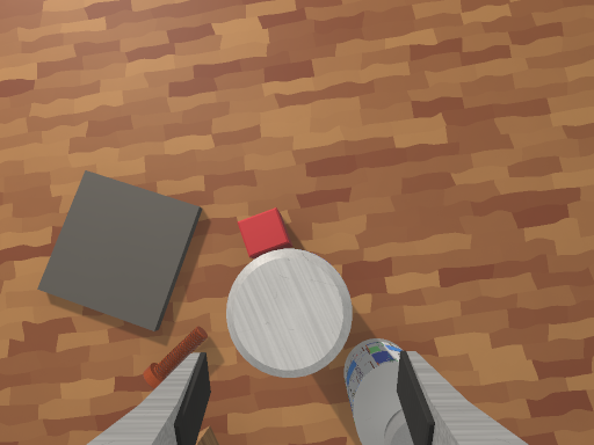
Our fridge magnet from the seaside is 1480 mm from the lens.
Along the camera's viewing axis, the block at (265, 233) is 252 mm out.
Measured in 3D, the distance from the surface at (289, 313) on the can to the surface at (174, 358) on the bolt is 158 mm.
